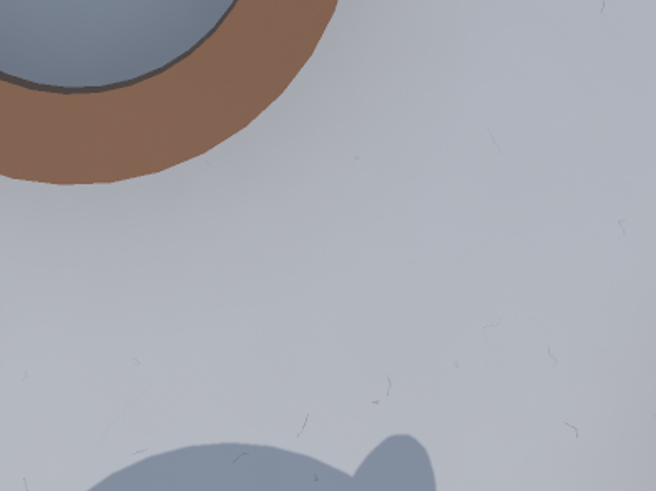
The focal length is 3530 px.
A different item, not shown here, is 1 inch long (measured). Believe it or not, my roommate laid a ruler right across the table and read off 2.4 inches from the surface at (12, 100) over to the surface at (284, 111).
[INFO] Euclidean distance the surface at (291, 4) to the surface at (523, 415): 4.1 inches
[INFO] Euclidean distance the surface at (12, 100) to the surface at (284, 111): 2.4 inches
